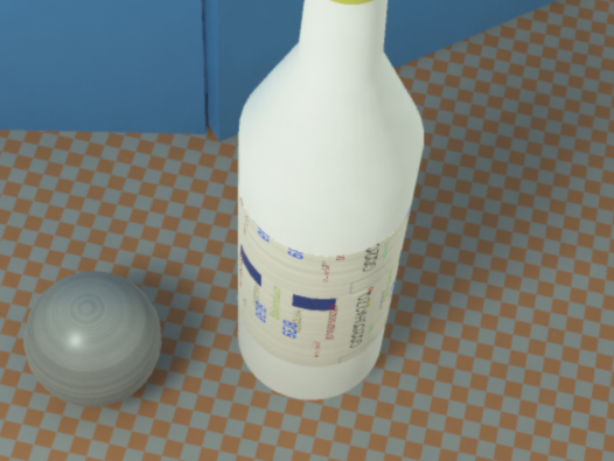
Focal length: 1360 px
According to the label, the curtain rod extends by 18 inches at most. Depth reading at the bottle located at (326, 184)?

~20.8 inches

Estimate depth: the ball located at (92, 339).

~25.1 inches

